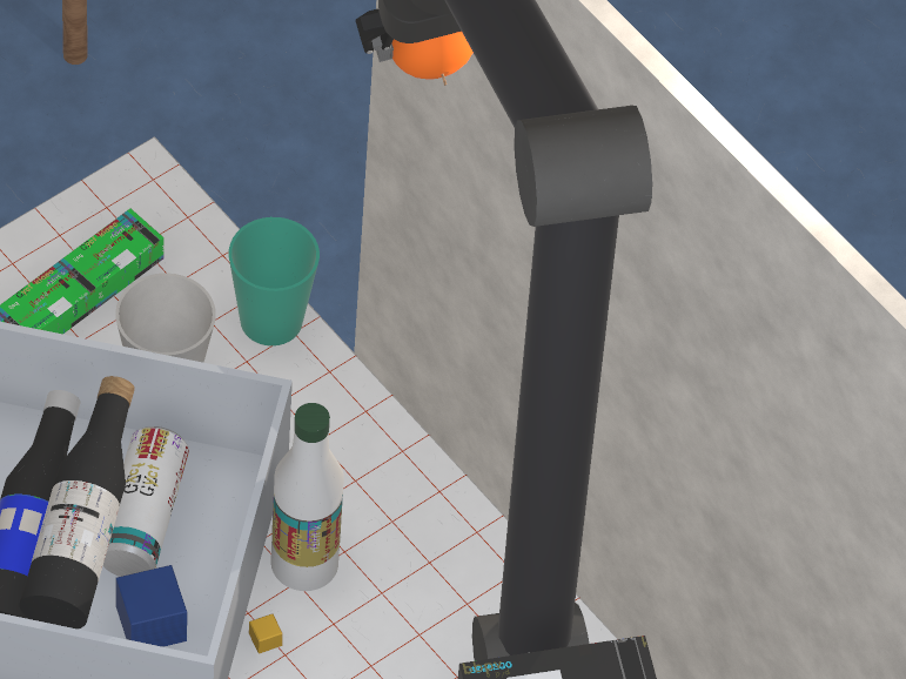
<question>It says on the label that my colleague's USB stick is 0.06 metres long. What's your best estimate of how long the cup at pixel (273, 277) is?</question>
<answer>0.12 metres</answer>
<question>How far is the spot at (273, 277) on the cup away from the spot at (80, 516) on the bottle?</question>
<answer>0.38 metres</answer>
